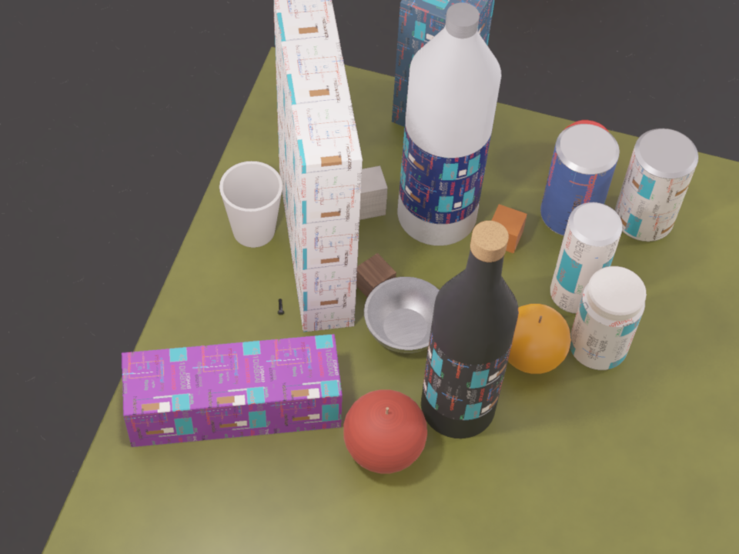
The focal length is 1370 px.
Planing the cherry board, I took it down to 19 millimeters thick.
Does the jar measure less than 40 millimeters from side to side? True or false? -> False
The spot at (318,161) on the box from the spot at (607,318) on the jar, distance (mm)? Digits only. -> 339
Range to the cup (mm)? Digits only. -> 1474
